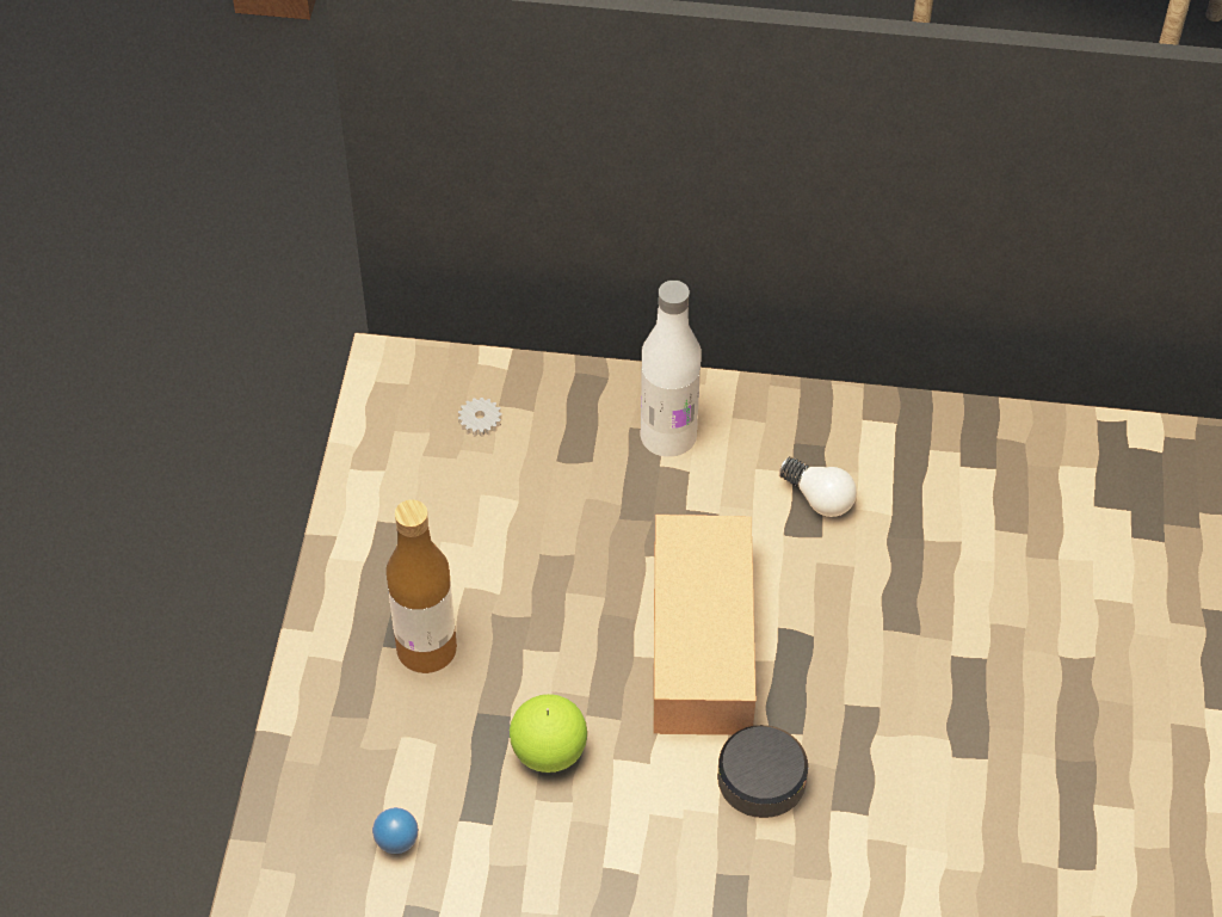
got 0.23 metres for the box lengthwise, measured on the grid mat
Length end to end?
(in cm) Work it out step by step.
Physical size = 23.0 cm (your figure)
So the length is 23.0 cm.
